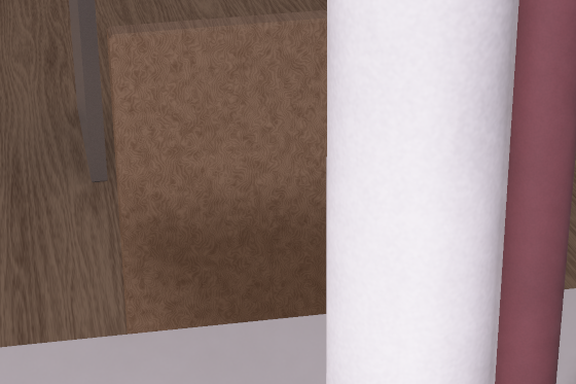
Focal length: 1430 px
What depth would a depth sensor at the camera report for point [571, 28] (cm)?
46cm
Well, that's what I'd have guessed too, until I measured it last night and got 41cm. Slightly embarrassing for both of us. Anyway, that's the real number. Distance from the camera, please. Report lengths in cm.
41cm
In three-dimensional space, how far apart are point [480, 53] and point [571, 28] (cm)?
25.9cm
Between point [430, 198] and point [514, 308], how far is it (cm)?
29cm
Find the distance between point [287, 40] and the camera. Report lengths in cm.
156.7cm
